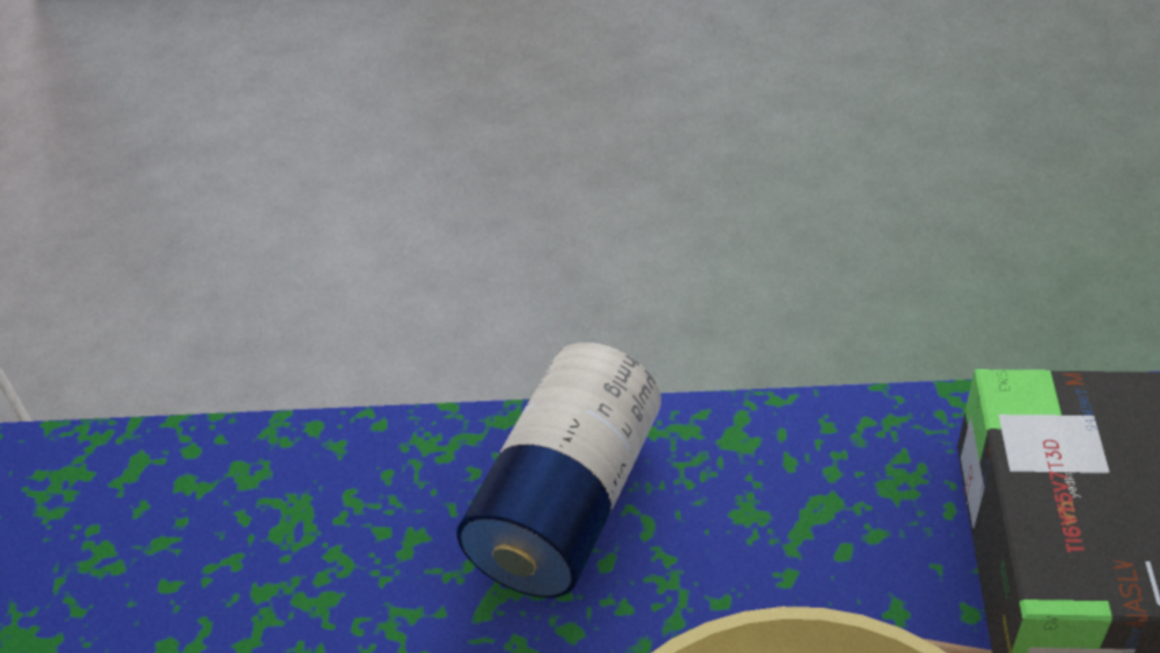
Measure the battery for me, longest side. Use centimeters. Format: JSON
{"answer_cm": 6.8}
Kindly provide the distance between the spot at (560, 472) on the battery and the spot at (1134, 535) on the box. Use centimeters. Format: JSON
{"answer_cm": 13.7}
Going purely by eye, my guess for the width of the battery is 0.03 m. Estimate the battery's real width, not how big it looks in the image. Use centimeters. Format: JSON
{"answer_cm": 3.1}
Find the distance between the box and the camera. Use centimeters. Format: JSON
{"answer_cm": 29.3}
